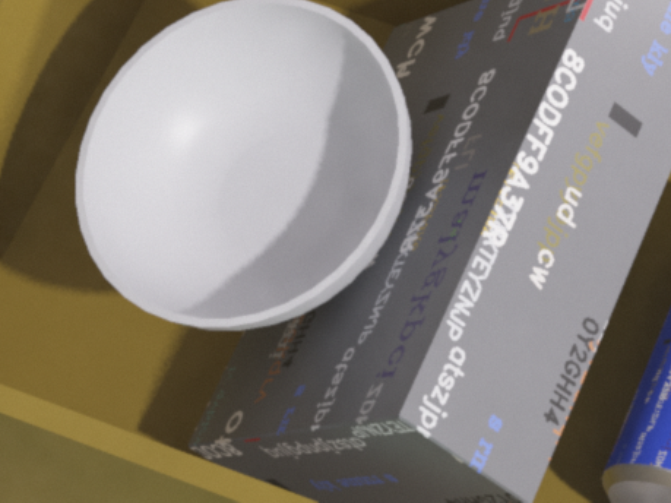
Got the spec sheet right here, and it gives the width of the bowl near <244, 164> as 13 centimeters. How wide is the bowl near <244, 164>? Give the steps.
Actual span ≈ 13.0 cm (as stated)
So the width is 13.0 cm.
